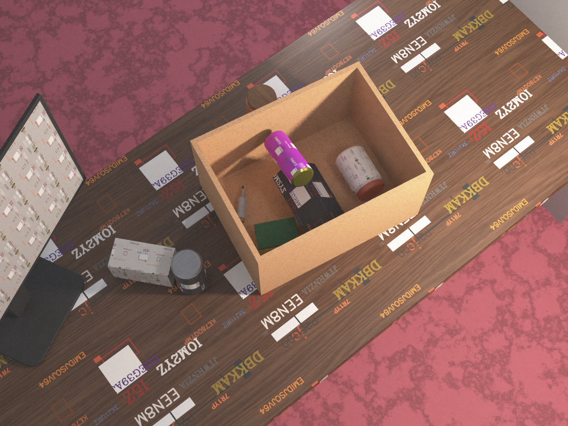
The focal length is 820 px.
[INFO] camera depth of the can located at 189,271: 1.67 meters
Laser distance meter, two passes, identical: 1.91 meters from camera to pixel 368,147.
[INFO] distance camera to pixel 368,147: 1.91 meters
